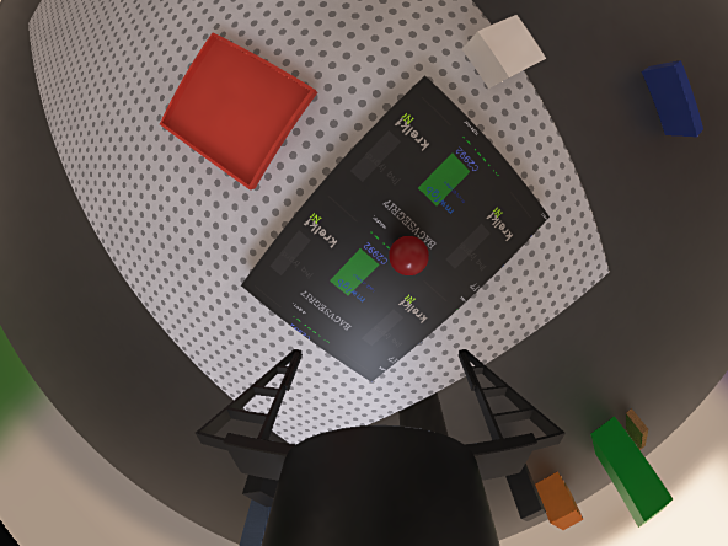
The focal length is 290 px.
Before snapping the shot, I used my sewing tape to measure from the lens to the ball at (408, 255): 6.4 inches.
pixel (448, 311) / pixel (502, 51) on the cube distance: 7 inches.
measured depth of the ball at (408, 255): 6.4 inches.
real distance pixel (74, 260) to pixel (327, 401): 52.4 inches.
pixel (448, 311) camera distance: 8 inches.
